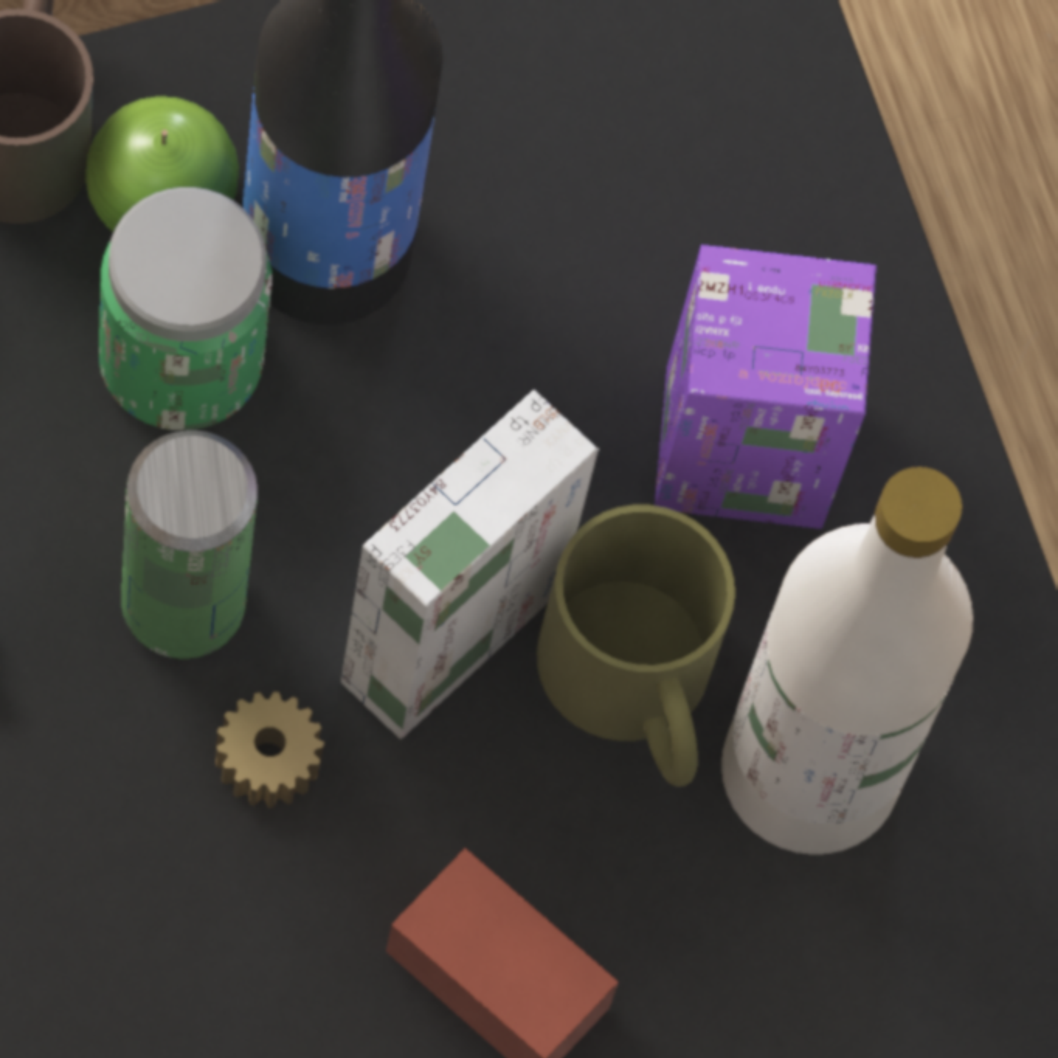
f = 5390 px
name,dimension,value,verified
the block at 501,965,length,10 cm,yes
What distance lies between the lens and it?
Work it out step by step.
Real span ≈ 10.0 cm (your figure)
Opposite edges: (420, 894), (581, 1036)
Span in the image = √((581 - 420)² + (1036 - 894)²) = 215 px
Distance from the camera = focal length × real span / span in the image = 5390 × 10.0 / 215 = 250.7 cm
